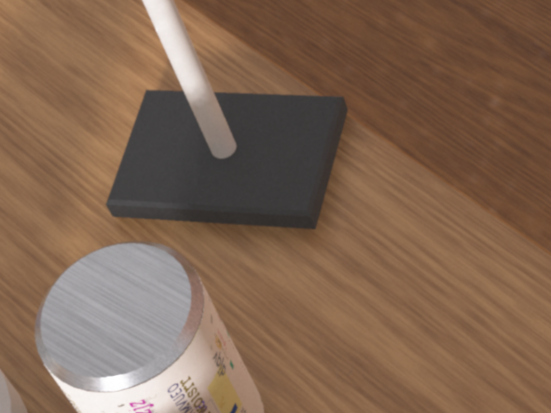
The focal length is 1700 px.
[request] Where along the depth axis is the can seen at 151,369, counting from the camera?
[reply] The distance from the camera to the can seen at 151,369 is 0.687 m.
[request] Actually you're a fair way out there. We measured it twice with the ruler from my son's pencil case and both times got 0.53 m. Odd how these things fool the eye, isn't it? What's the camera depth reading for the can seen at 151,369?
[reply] Relative to the camera, the can seen at 151,369 sits at a depth of 0.53 m.
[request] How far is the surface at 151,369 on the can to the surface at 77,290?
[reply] Going straight from the surface at 151,369 on the can to the surface at 77,290 covers 0.042 m.
